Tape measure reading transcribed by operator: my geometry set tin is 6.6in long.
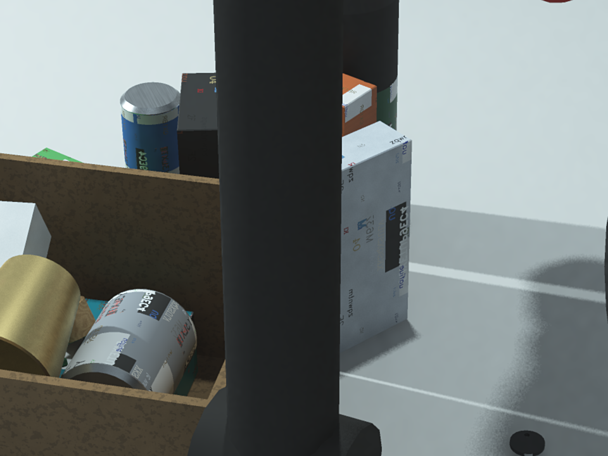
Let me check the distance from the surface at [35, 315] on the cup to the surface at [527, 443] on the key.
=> 15.6in
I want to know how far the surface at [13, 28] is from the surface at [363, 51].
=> 23.5in
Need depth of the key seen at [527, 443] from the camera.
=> 51.9in
